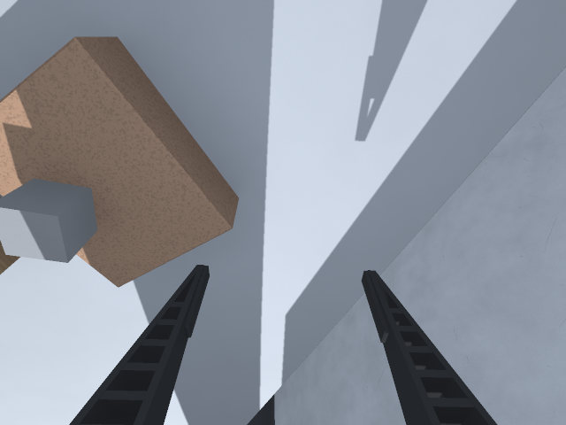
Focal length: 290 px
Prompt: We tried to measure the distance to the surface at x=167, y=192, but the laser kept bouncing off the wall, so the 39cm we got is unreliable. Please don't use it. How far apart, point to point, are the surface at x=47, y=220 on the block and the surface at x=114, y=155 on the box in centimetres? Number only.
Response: 3

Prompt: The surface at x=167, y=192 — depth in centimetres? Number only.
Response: 11

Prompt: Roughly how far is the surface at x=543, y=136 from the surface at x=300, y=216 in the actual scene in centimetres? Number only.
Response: 30

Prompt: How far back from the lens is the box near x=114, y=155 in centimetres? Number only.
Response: 11

